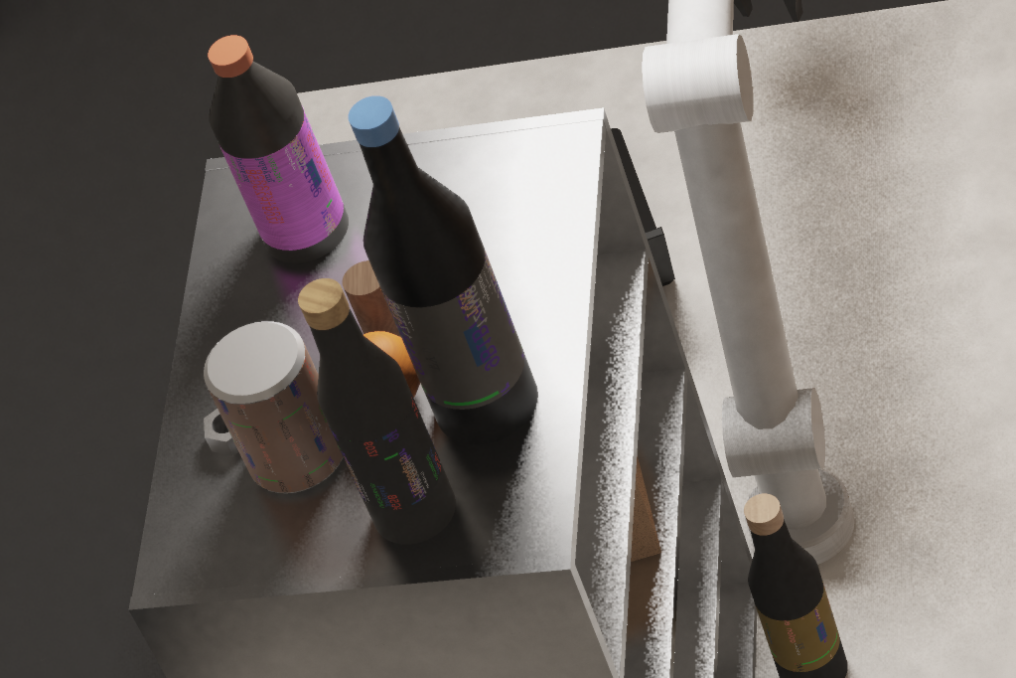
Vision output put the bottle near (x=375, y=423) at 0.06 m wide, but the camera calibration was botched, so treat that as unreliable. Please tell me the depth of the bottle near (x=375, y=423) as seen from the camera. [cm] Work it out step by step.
True size ≈ 5.8 cm
Edges: (330, 427), (410, 392)
Size in pixels = sqrt((410 - 330)^2 + (427 - 392)^2) = 87 px
Focal length ≈ 3420 px
Depth = focal length * true size / size in pixels = 3420 * 5.8 / 87 = 228.0 cm
